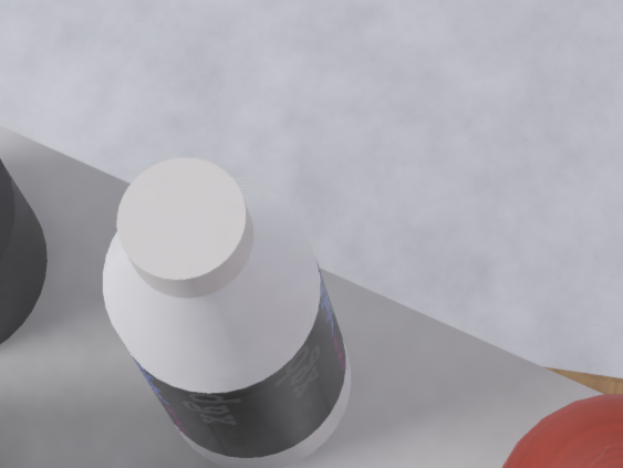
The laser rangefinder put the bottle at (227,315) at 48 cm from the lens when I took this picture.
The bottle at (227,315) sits 48 cm from the camera.
